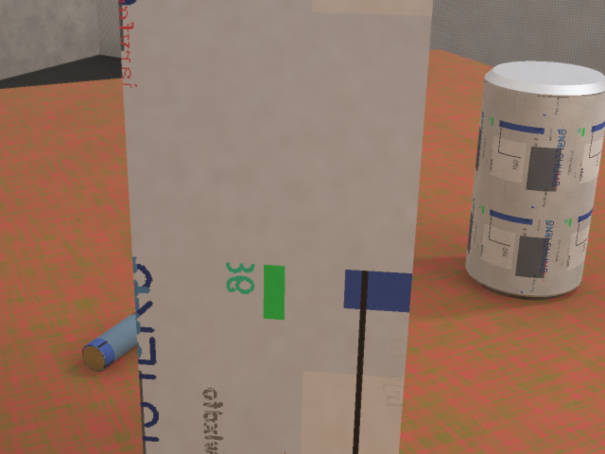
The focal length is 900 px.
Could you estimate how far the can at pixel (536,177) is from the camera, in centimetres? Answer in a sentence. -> The distance between the lens and the can at pixel (536,177) is 47.7 cm.
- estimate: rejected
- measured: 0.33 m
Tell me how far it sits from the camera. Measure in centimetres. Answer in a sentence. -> The camera sees the can at pixel (536,177) at a depth of 33 cm.
